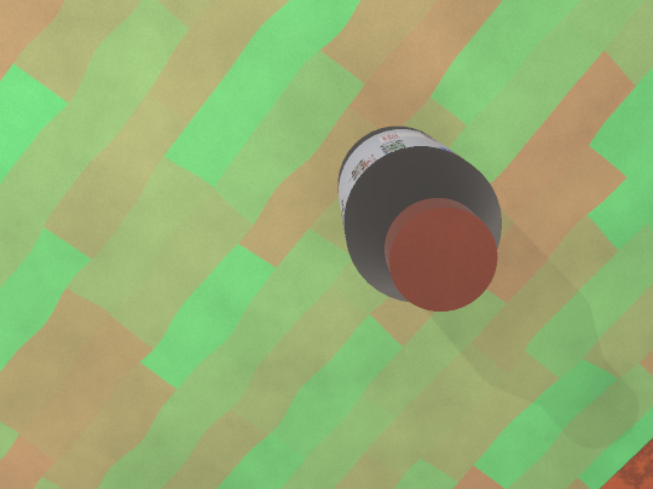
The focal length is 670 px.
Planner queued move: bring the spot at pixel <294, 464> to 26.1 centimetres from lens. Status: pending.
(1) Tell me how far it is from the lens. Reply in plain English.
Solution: It's about 33.1 centimetres away.
